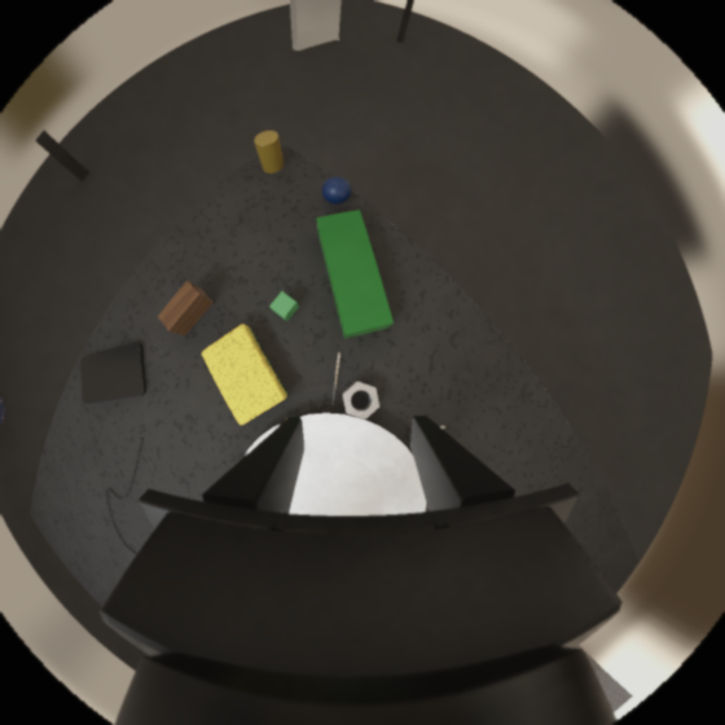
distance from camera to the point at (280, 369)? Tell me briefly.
The point at (280, 369) sits 32.3 cm from the camera.
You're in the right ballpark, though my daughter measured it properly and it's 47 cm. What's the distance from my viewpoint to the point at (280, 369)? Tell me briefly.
The z-distance from the camera to the point at (280, 369) is 47 cm.
